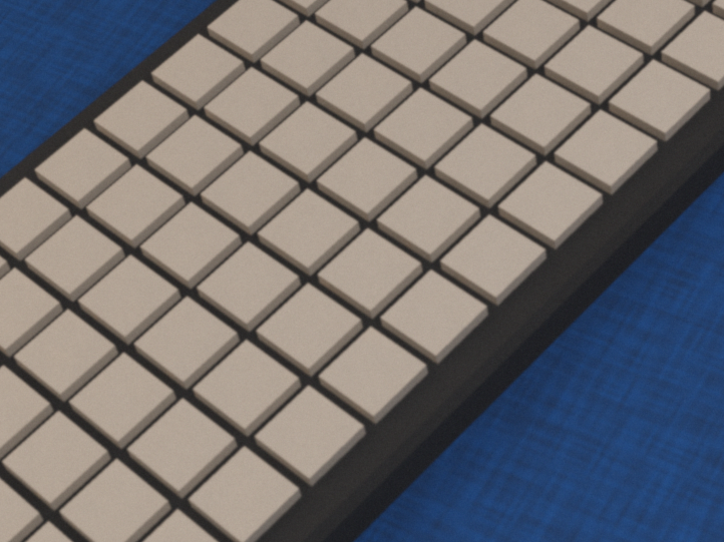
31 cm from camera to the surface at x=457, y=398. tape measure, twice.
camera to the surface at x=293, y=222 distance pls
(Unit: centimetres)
33.4 cm.

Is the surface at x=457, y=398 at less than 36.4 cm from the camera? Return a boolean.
True

